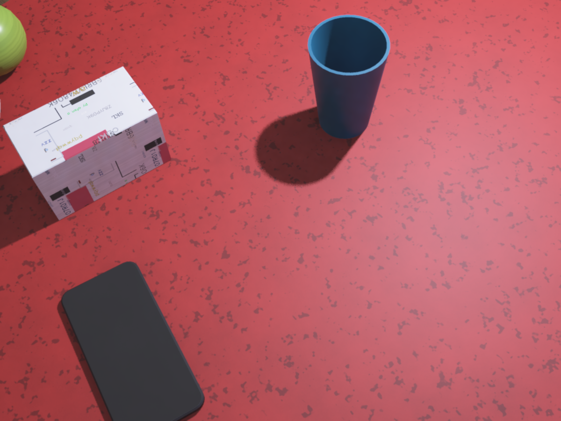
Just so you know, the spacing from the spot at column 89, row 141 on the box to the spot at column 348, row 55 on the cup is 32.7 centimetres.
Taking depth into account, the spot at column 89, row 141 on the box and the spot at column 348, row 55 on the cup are 32.7 centimetres apart.
